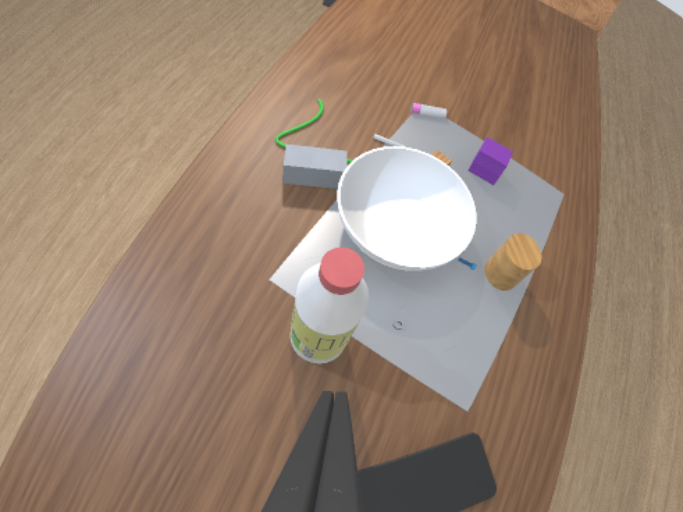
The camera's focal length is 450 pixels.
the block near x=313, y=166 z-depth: 49.7 centimeters
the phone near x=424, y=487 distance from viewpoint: 38.1 centimeters
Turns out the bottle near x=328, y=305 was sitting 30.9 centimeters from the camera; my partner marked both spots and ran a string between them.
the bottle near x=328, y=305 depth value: 30.9 centimeters
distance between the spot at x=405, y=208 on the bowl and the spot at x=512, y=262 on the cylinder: 13.8 centimeters
